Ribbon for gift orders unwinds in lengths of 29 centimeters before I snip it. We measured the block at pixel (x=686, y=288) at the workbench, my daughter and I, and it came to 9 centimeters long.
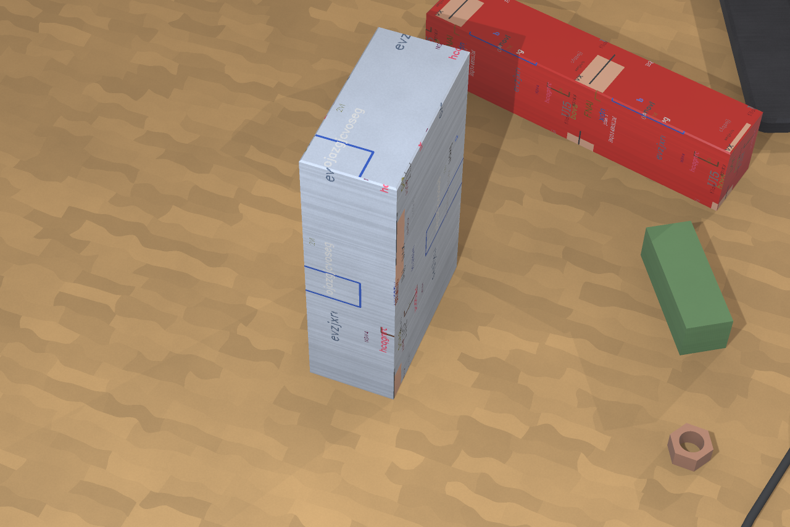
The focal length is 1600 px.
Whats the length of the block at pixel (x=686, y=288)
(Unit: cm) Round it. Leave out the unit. 9
